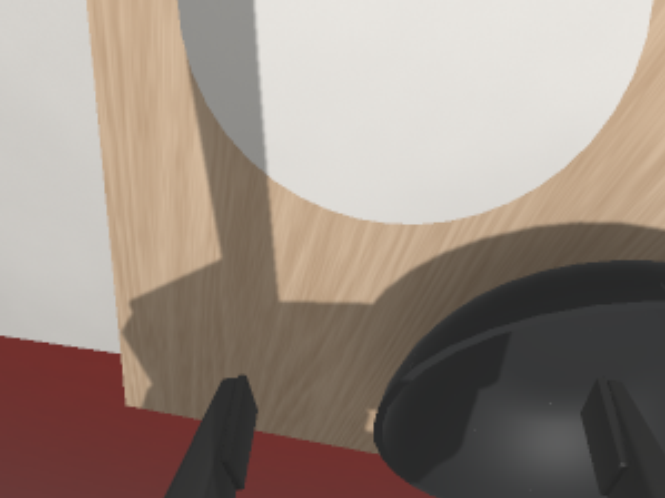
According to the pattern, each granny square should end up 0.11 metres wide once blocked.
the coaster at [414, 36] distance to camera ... 0.132 metres
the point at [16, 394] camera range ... 1.759 metres
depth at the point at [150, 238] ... 0.195 metres
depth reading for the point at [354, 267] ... 0.193 metres
